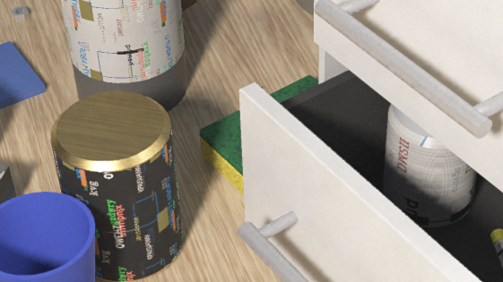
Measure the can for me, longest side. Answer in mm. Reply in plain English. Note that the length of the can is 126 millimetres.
According to the information above, 126 millimetres.
